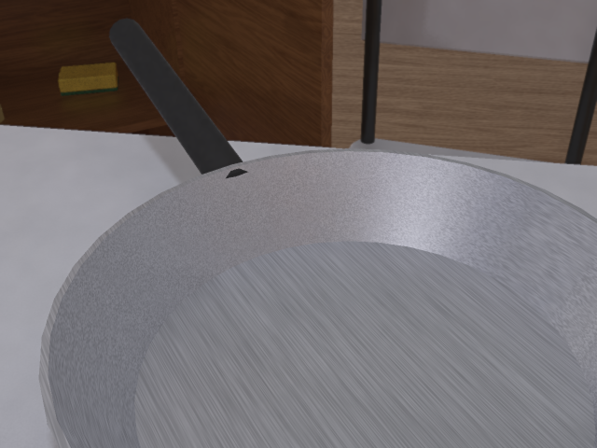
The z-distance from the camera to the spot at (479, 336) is 303 millimeters.
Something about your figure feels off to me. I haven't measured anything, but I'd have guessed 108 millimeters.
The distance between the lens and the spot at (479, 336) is 303 millimeters.
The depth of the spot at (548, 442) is 256 millimeters.
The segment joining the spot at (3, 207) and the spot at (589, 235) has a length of 319 millimeters.
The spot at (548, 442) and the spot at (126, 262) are 188 millimeters apart.
